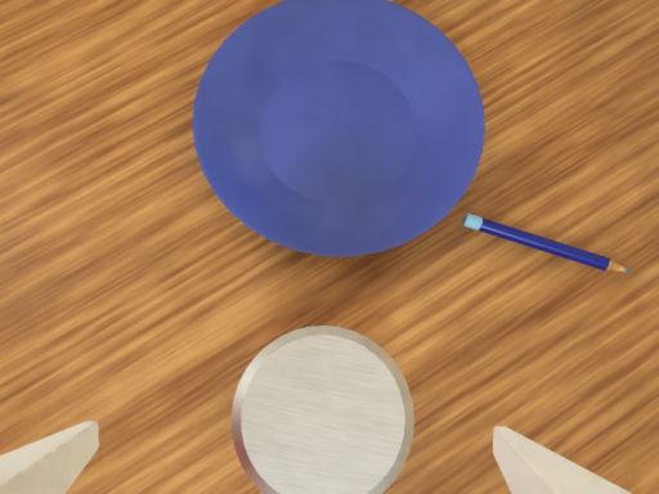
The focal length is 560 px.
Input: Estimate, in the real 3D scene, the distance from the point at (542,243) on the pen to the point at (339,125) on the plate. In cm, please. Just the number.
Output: 14.5
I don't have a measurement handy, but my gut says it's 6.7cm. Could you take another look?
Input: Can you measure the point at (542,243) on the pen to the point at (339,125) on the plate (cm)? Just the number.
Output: 14.5
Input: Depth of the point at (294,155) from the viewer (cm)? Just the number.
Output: 35.3
